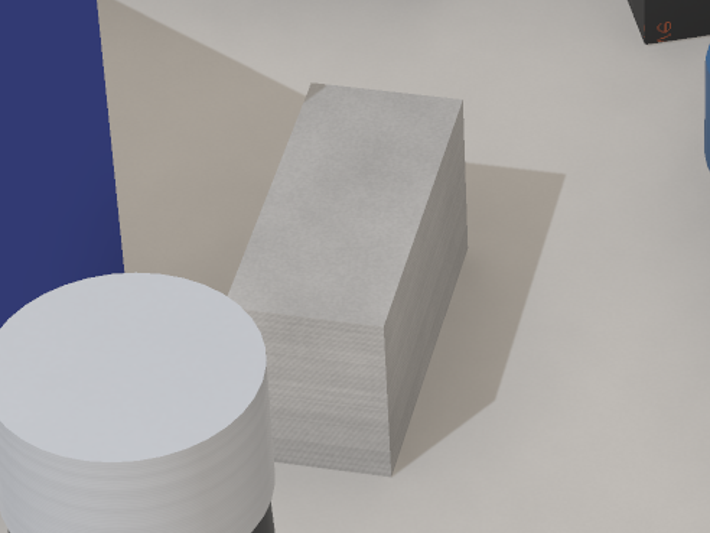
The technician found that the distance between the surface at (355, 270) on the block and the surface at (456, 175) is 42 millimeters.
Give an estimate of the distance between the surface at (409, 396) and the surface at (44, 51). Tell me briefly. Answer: It comes to 90 millimeters.
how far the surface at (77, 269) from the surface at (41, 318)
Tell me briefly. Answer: I get 327 millimeters.
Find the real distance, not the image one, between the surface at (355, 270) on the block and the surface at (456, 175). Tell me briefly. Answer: It comes to 42 millimeters.
